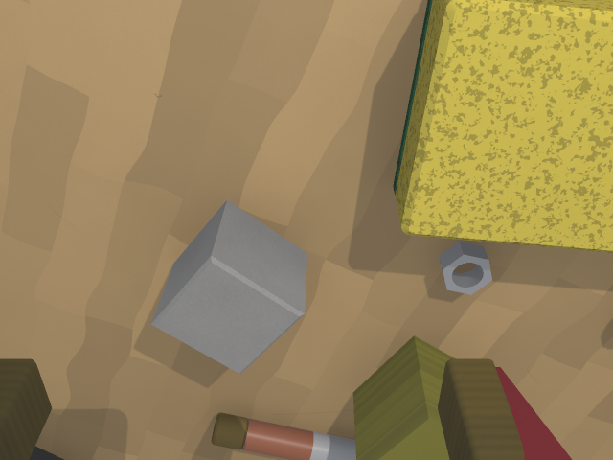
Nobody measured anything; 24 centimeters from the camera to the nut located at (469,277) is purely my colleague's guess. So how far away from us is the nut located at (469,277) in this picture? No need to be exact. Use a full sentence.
The distance from the camera to the nut located at (469,277) is 21 centimeters.
